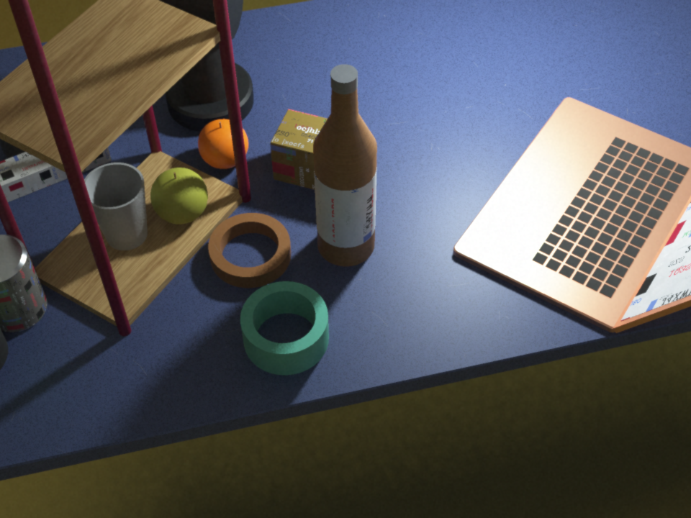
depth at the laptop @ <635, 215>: 53.9 inches
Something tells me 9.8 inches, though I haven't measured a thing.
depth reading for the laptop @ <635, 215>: 53.9 inches
